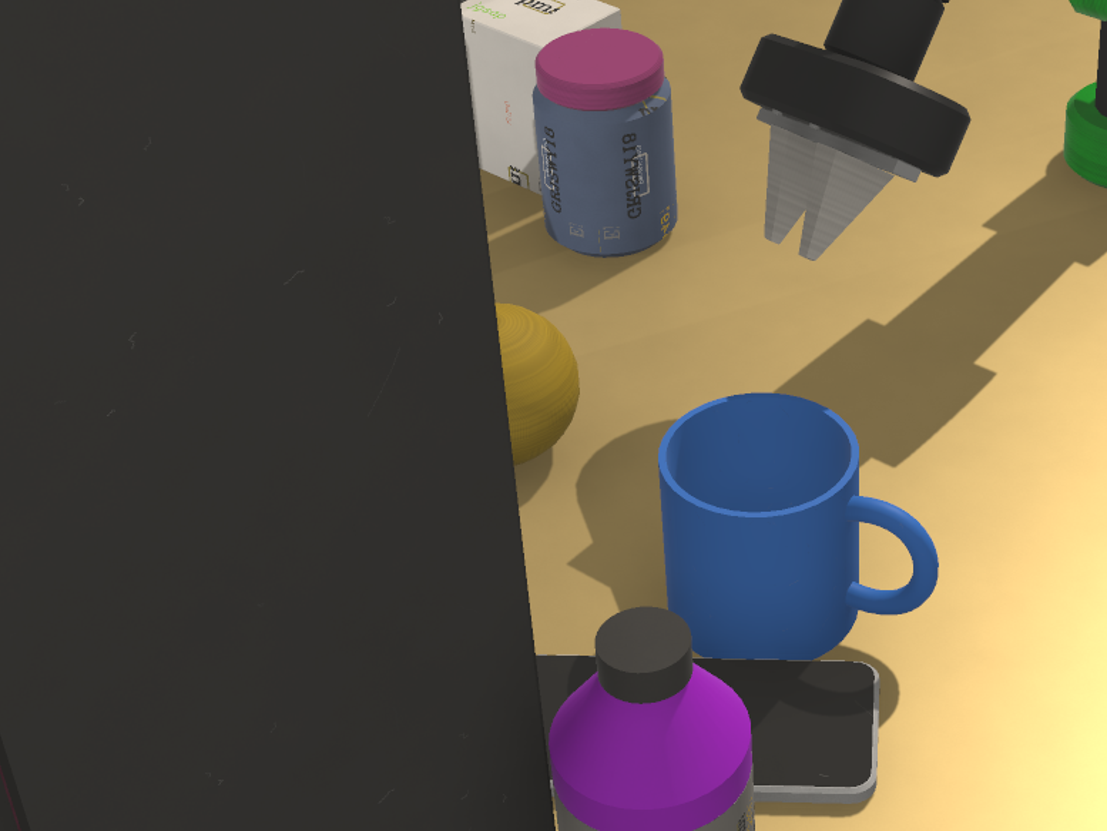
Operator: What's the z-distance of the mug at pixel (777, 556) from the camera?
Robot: 816 mm
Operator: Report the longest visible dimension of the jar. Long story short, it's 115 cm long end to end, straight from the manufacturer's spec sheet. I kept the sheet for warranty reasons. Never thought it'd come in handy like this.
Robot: About 115 mm, going by the photo. Is 115 cm a typo?
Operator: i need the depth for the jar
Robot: 1050 mm
